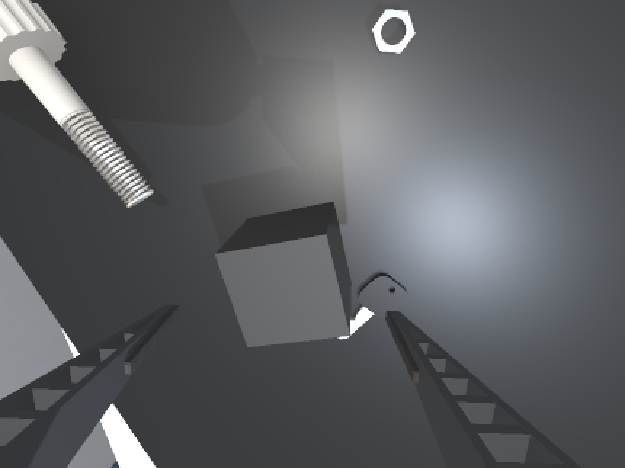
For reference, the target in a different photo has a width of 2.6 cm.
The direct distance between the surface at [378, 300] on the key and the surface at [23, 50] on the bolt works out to 21.5 cm.
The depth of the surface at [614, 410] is 21.5 cm.
